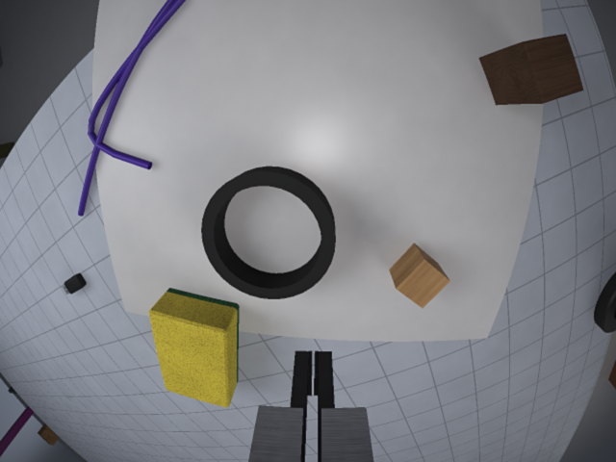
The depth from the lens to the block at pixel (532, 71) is 5 in.
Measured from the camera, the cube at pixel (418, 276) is 8 in away.
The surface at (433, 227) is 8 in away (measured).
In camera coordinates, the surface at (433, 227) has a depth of 8 in.
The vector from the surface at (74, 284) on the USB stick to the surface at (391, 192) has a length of 13 in.
